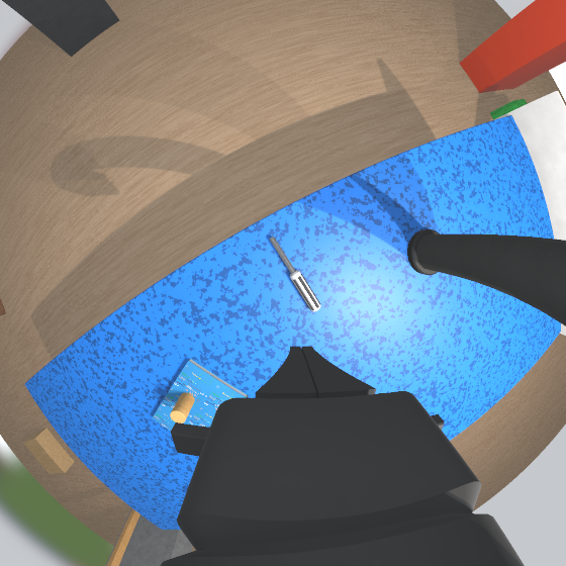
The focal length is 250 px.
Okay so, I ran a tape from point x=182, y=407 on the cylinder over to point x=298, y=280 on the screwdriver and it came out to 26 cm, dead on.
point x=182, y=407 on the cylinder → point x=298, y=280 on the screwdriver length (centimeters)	26
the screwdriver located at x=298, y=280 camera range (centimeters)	34
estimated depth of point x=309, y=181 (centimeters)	92
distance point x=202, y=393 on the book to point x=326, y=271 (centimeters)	28
